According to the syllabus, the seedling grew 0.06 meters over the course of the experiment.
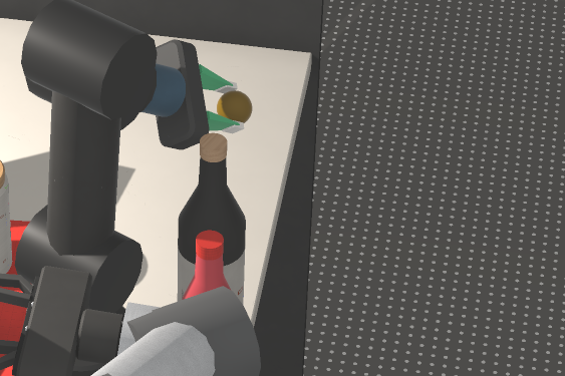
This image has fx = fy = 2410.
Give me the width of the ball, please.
0.04 meters
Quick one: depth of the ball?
2.86 meters
